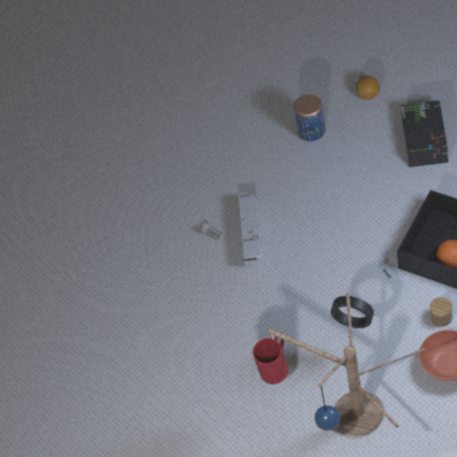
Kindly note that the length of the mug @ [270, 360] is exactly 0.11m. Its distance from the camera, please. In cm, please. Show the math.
True span ≈ 11.0 cm (as stated)
Opposite edges: (267, 338), (273, 383)
Span in the image = sqrt((273 - 267)^2 + (383 - 338)^2) = 45 px
Focal length ≈ 1660 px
Depth = focal length * true span / span in the image = 1660 * 11.0 / 45 = 405.8 cm
